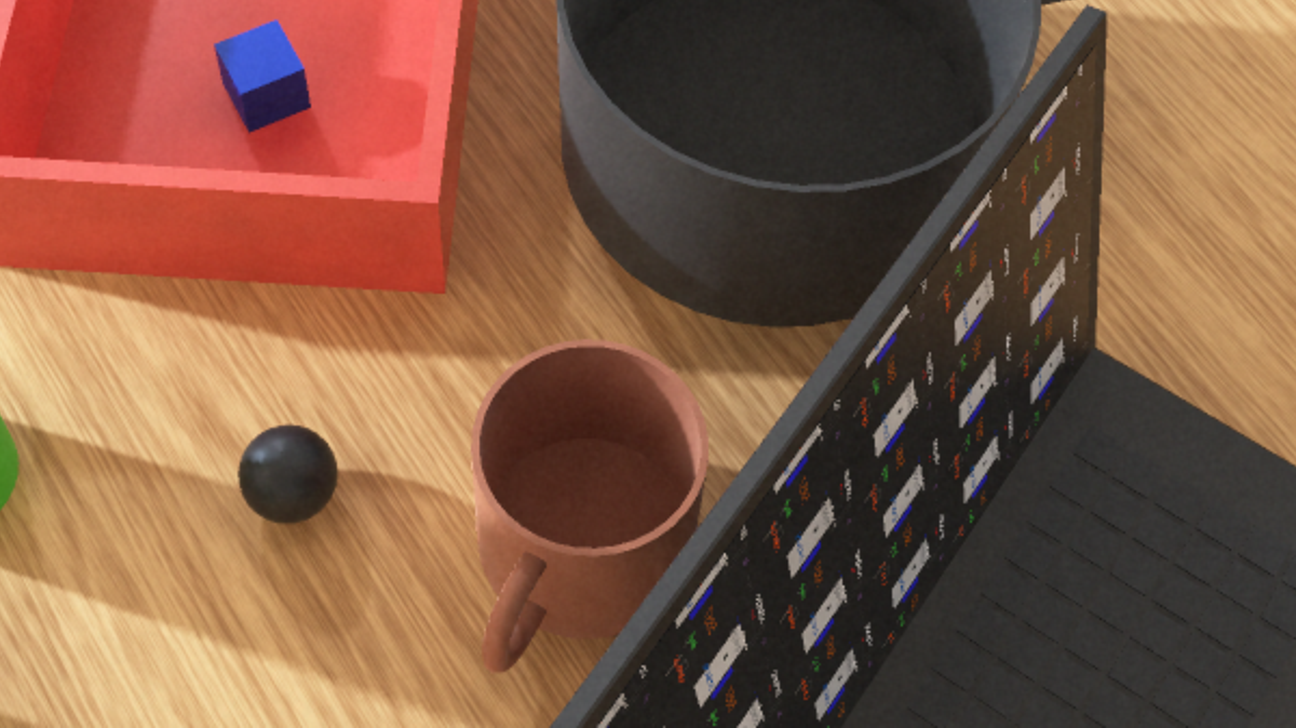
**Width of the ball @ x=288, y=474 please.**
About 38 mm.

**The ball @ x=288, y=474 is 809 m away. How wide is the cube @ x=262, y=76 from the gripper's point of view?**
About 33 mm.

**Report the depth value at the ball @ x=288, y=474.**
I think there's been a mix-up: it looks like 809 mm, not 809 m.

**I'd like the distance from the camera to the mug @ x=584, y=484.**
About 846 mm.

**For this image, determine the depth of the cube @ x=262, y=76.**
About 914 mm.

